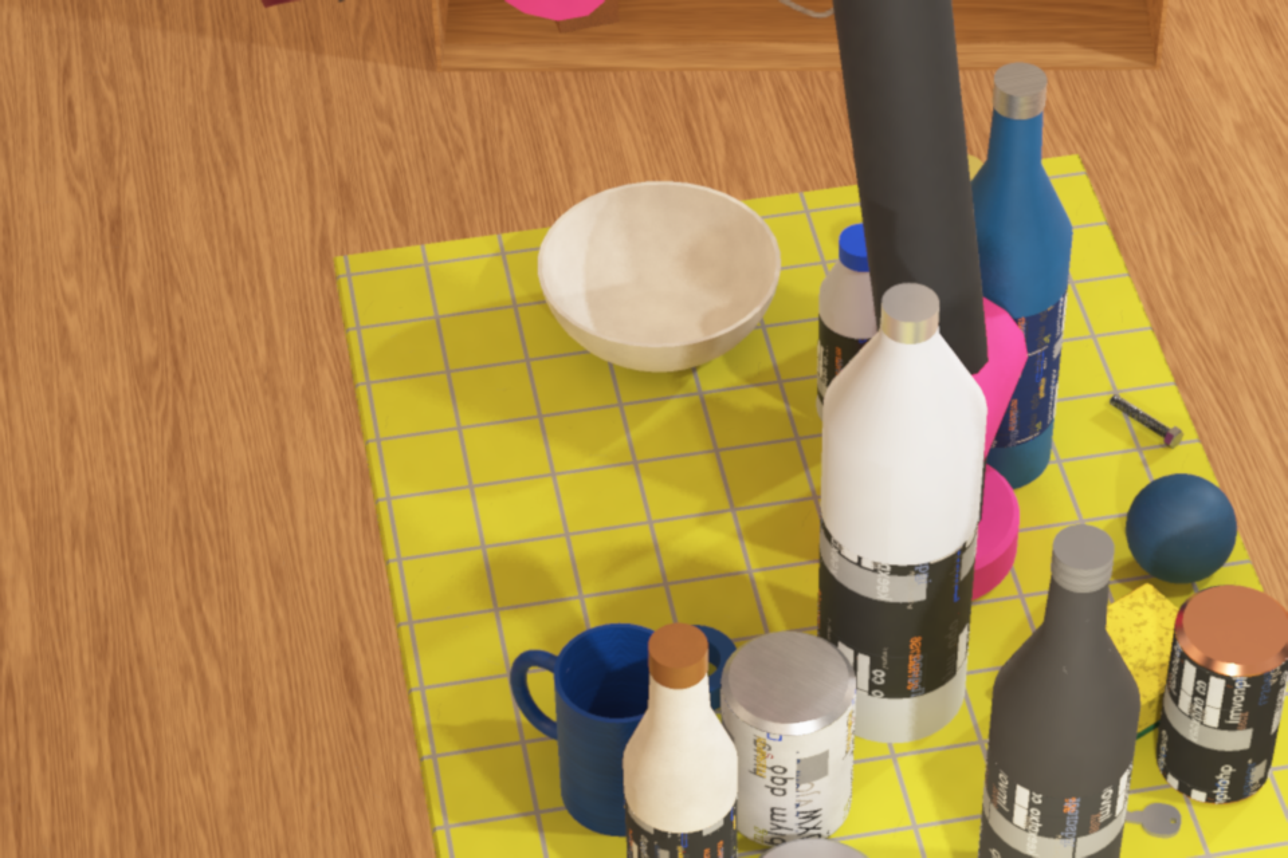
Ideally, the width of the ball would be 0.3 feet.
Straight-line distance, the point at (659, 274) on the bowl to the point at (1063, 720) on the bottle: 2 feet.
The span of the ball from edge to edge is 0.2 feet.
